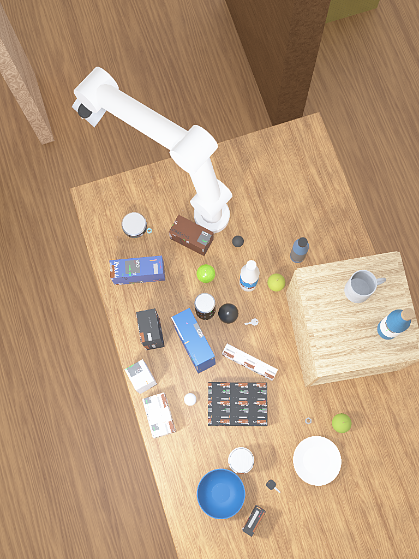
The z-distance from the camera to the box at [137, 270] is 2.29 meters.
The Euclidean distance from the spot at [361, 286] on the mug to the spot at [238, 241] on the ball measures 0.49 meters.
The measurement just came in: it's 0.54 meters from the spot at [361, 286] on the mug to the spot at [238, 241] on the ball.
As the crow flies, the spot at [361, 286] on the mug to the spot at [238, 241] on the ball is 0.54 meters.
